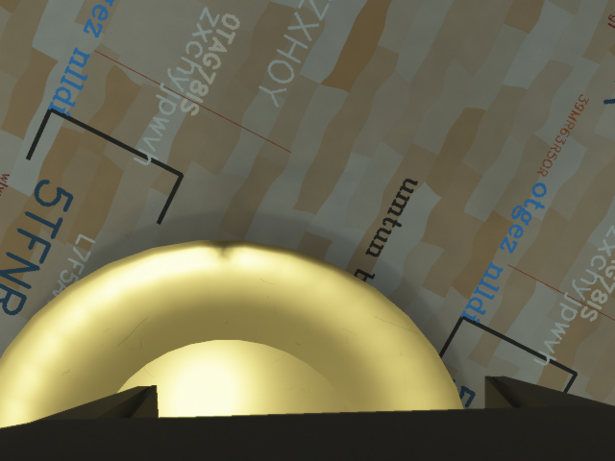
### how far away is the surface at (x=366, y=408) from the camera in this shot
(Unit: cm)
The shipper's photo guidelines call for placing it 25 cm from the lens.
21 cm

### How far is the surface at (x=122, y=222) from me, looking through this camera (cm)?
21 cm

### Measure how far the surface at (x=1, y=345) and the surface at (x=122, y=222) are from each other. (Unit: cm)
7 cm

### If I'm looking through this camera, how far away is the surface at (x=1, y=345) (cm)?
21 cm

